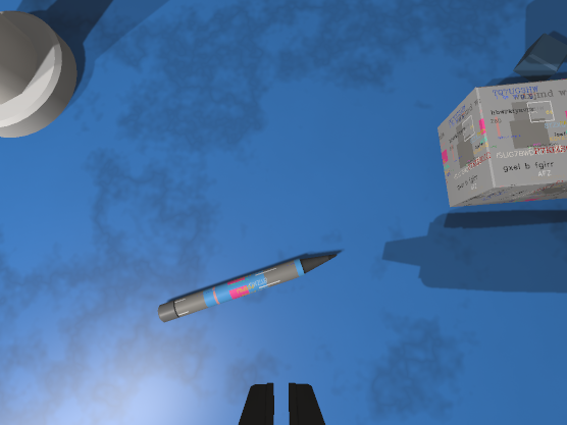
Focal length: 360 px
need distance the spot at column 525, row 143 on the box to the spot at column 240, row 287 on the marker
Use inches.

6.9 in

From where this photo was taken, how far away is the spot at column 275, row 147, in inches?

9.7 in

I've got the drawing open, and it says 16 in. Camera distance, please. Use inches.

16 in

